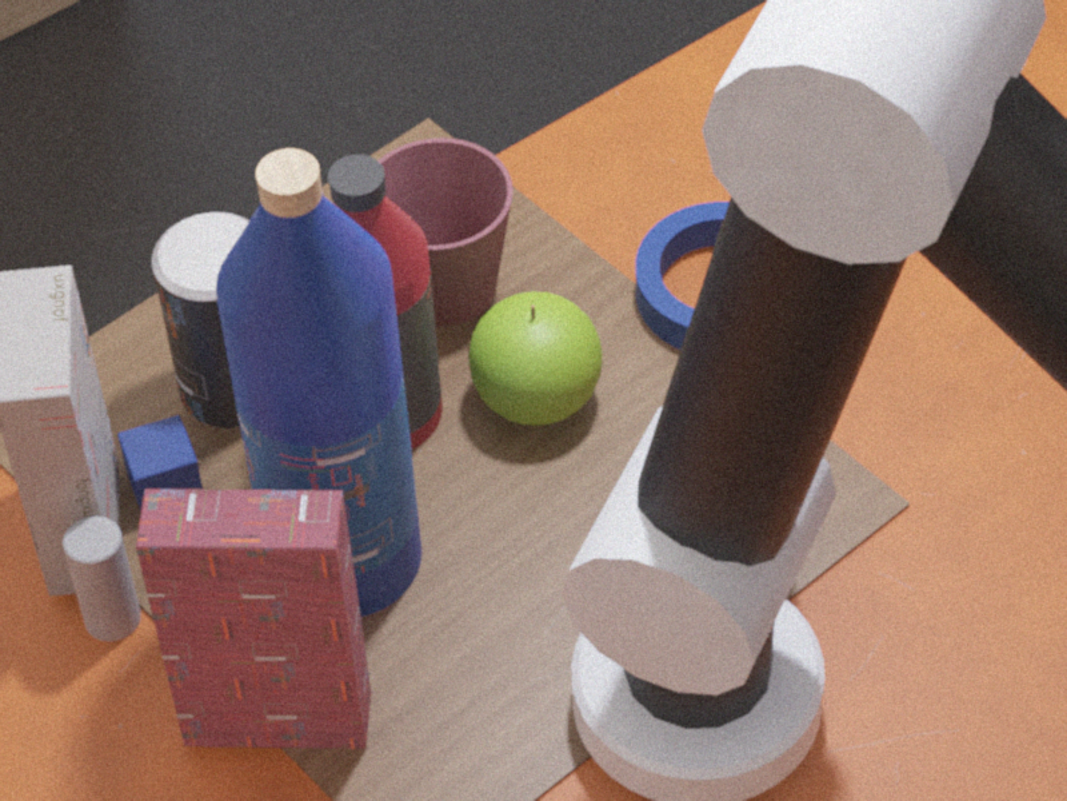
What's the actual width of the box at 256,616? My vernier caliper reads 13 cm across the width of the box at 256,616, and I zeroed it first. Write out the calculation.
Real size ≈ 13.0 cm (from the question)
No estimate is needed, so the answer is 13.0 cm.
